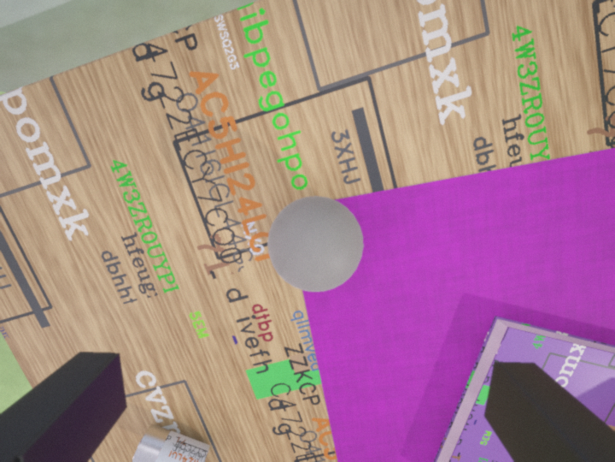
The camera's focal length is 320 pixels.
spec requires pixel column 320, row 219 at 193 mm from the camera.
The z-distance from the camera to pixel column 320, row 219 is 166 mm.
